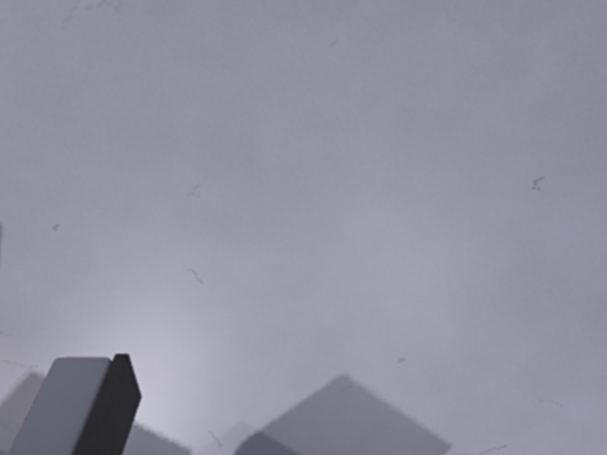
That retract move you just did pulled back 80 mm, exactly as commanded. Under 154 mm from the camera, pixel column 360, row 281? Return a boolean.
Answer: false
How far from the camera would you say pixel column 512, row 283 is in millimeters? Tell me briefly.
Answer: 183 mm or so.
